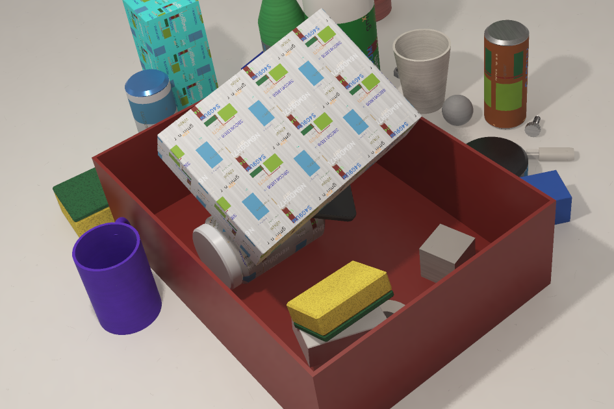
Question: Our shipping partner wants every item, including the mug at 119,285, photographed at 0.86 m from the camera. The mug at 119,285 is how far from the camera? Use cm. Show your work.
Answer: True span ~ 6.7 cm
Opposite edges: (86, 291), (150, 265)
Apparent span = sqrt((150 - 86)**2 + (291 - 265)**2) = 69 px
Focal length ~ 930 px
Depth = focal length * true span / apparent span = 930 * 6.7 / 69 = 90.3 cm
